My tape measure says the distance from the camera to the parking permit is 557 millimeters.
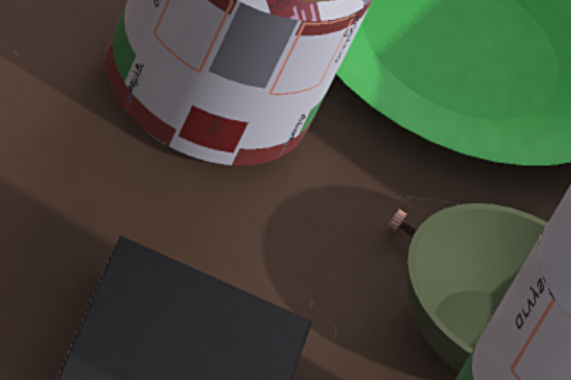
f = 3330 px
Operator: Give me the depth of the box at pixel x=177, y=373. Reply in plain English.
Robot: Roughly 1233 millimeters.
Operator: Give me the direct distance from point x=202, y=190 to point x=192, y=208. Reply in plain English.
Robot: About 12 millimeters.
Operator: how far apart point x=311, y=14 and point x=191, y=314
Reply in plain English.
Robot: Roughly 128 millimeters.
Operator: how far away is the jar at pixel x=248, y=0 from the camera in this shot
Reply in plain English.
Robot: Maybe 1284 millimeters.
